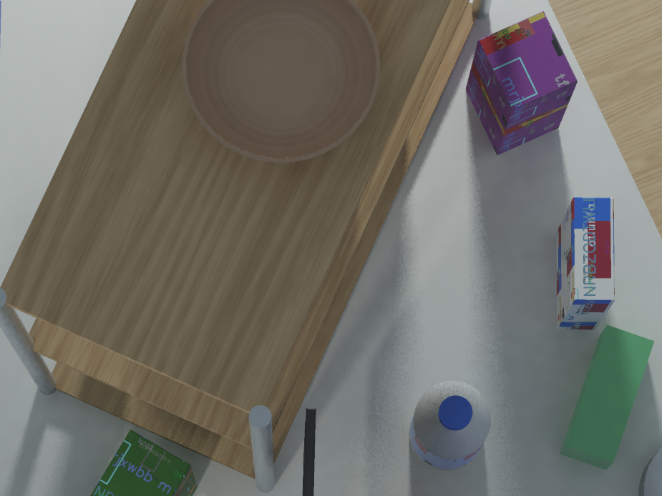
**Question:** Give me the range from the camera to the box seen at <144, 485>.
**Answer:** It's about 2.75 m away.

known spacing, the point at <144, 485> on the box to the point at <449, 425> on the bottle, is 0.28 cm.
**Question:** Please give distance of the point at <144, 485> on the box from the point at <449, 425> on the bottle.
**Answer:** It looks closer to 0.28 m, so I'd double-check that 0.28 cm.

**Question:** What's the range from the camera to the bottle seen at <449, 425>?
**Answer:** About 2.79 m.

